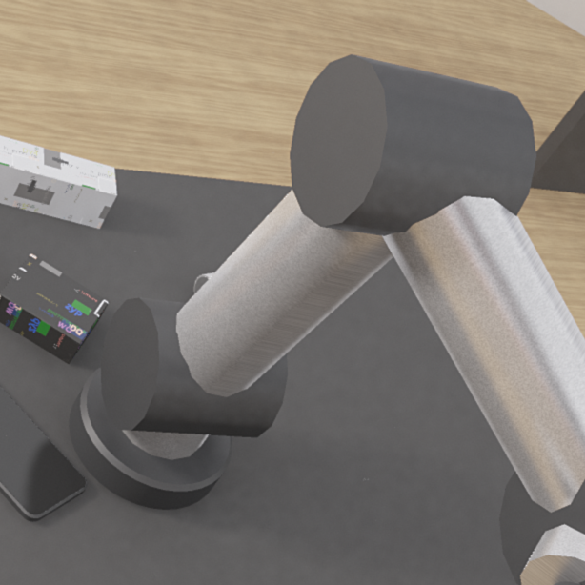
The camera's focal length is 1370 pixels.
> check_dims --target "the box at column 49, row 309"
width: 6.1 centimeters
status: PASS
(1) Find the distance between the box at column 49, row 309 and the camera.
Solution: 88 centimeters.
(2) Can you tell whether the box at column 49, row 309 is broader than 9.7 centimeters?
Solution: No.
